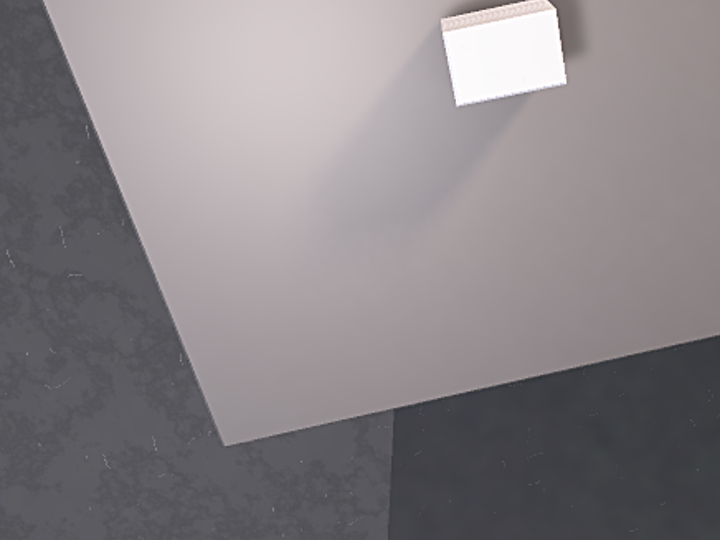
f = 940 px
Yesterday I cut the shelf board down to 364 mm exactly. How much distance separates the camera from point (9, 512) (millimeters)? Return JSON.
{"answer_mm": 1369}

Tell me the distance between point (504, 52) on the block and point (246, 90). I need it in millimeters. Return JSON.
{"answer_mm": 124}

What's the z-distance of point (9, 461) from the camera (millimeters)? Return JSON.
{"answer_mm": 1335}

